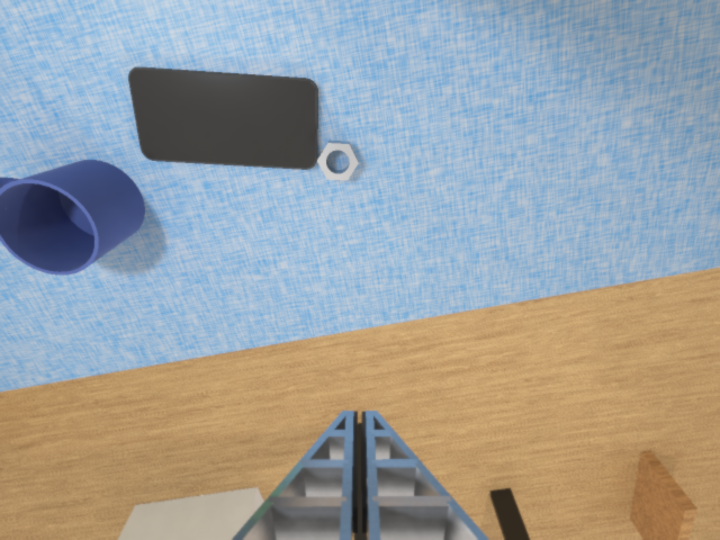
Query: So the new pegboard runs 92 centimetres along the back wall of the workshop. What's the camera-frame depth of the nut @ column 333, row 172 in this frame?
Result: 35.9 centimetres
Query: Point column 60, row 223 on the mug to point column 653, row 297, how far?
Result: 170.3 centimetres
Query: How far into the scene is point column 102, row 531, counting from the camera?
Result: 196.5 centimetres
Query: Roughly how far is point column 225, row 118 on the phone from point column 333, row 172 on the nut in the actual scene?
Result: 10.3 centimetres
